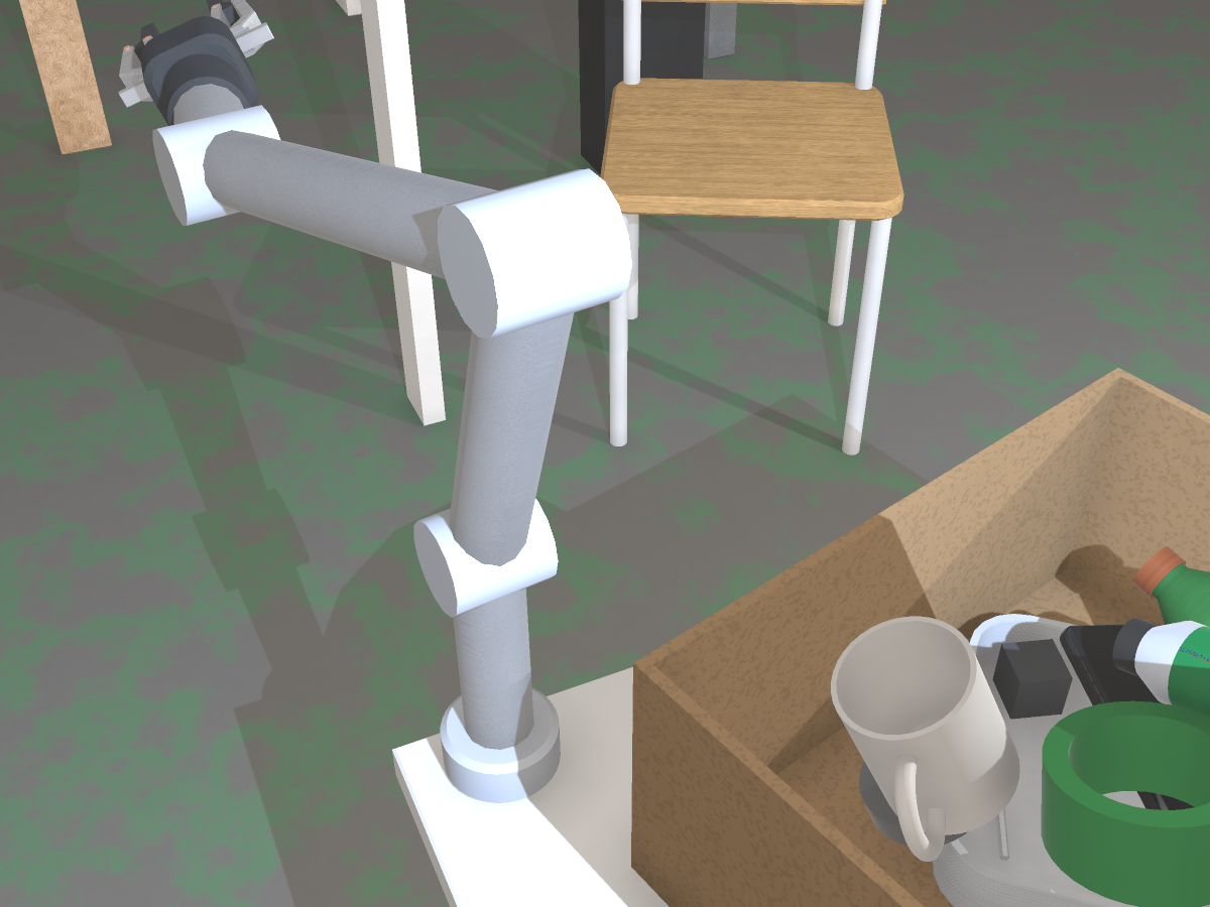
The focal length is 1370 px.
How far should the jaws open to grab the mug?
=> Roughly 7.2 cm
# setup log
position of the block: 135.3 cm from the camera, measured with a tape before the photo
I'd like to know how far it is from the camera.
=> 135.3 cm
